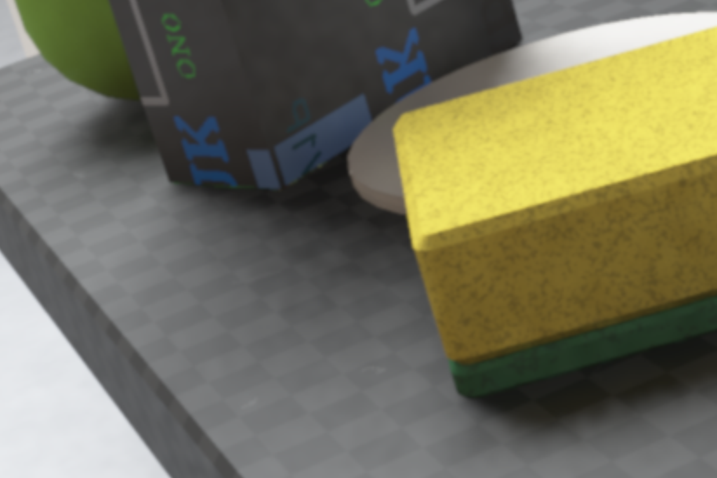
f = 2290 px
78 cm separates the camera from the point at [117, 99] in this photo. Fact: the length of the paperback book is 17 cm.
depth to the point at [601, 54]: 66 cm
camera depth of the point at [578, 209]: 47 cm
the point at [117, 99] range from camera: 78 cm
